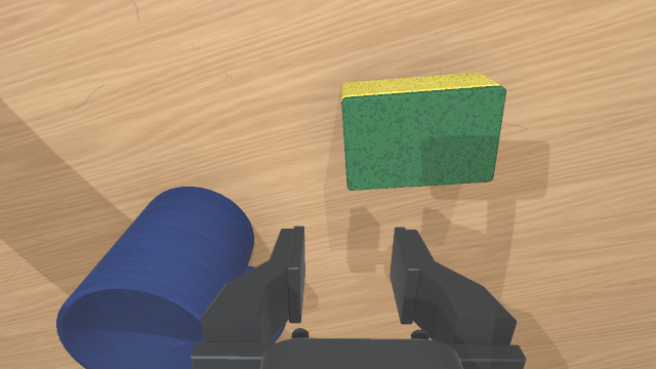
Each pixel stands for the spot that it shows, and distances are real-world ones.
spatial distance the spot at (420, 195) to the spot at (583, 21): 0.142 meters.
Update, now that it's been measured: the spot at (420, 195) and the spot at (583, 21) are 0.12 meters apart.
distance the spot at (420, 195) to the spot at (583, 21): 0.12 meters.
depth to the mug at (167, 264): 0.168 meters.
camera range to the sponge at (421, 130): 0.172 meters.
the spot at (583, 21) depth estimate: 0.179 meters.
